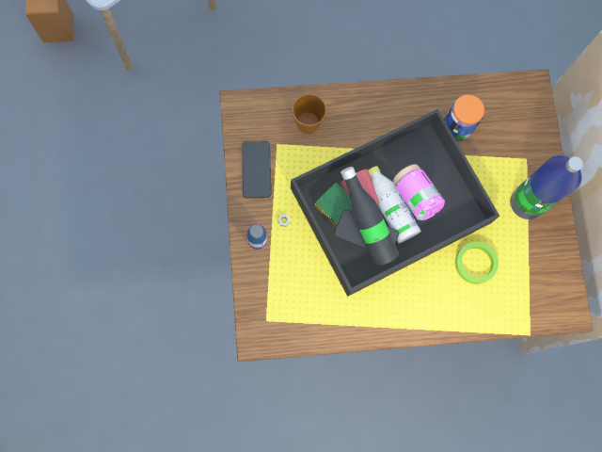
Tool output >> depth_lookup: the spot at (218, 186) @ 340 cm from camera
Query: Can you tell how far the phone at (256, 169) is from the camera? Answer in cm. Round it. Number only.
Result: 241
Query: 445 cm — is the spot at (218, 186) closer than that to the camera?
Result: yes
